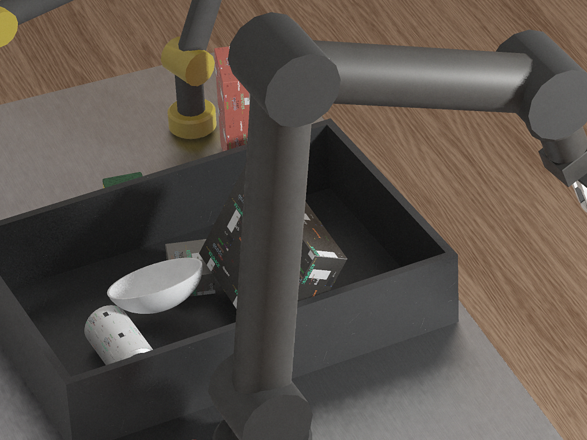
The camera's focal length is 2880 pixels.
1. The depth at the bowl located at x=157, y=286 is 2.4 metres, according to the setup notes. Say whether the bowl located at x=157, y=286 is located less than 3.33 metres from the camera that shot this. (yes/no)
yes
